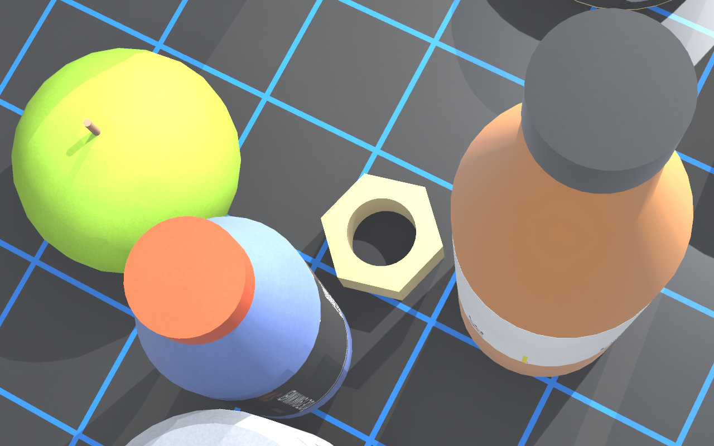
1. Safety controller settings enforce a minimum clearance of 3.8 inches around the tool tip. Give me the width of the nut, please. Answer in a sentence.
The physical width of the nut comes out to 1.5 inches.
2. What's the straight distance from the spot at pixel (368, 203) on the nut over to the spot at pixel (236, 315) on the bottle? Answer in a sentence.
The distance from the spot at pixel (368, 203) on the nut to the spot at pixel (236, 315) on the bottle is 5.7 inches.
